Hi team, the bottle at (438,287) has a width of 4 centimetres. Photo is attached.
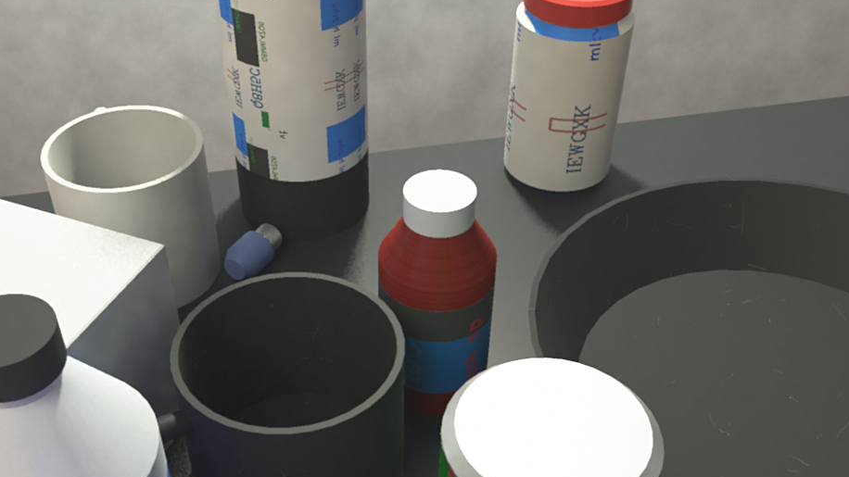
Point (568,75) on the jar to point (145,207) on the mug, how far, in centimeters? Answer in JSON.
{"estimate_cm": 19}

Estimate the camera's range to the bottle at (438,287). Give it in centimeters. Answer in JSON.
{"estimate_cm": 34}

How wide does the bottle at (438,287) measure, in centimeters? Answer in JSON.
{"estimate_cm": 4}

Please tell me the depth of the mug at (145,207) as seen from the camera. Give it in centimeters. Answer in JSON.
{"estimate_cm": 39}

